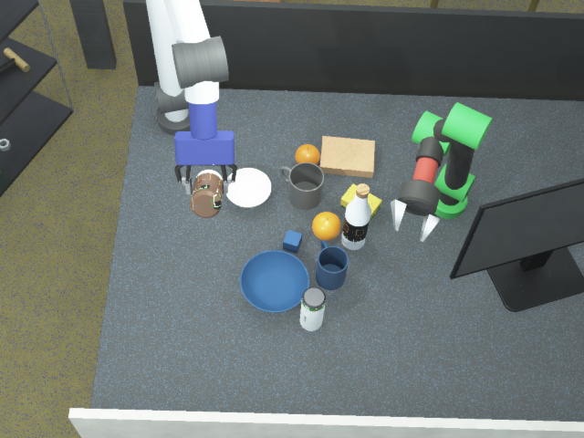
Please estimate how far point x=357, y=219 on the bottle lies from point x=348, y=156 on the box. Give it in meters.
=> 0.29 metres
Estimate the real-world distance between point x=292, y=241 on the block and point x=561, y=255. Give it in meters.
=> 0.67 metres
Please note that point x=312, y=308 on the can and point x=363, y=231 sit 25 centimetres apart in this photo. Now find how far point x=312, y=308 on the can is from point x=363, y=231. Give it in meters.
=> 0.25 metres
